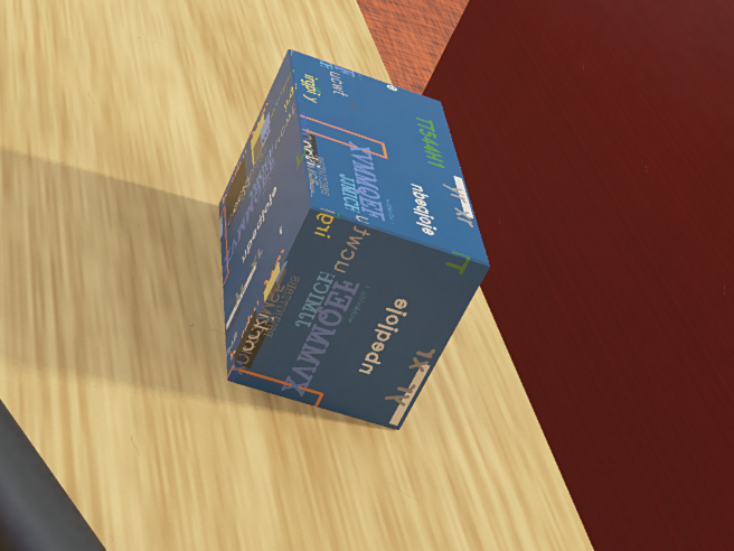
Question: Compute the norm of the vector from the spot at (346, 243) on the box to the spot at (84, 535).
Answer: 14.9 centimetres

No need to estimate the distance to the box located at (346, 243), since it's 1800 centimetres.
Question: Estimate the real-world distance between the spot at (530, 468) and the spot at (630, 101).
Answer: 77.3 centimetres

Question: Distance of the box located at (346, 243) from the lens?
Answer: About 54.4 centimetres, going by the photo. Is 1800 centimetres a typo?

